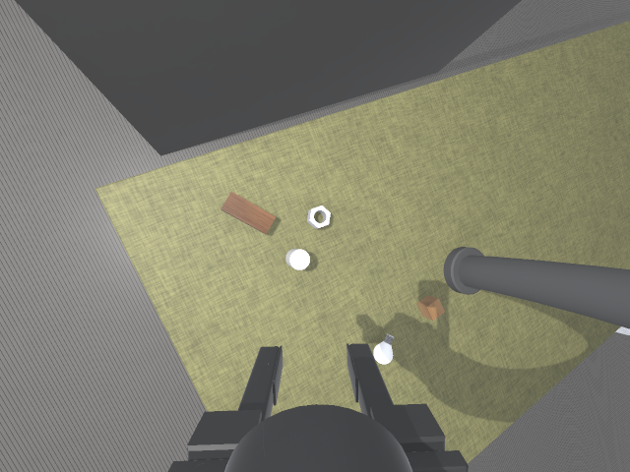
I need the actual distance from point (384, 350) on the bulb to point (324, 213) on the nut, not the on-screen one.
24.3 cm

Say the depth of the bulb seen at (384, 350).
41 cm

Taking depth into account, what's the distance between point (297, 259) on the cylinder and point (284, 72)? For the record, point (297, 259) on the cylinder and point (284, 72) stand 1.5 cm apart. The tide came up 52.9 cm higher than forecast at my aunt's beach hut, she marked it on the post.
About 73.5 cm, going by the photo. Is 1.5 cm a typo?

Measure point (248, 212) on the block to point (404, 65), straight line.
120.5 cm

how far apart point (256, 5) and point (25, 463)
163.2 cm

